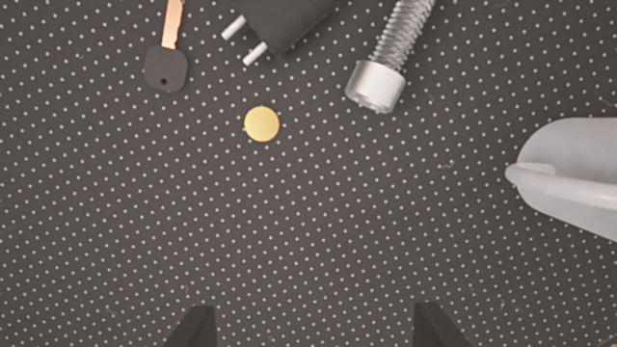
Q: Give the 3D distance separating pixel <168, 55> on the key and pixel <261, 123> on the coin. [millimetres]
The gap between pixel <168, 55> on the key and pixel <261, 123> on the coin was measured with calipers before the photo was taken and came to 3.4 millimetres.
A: About 72 millimetres, going by the photo. Is 3.4 millimetres a typo?
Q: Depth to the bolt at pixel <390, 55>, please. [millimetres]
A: 162 millimetres
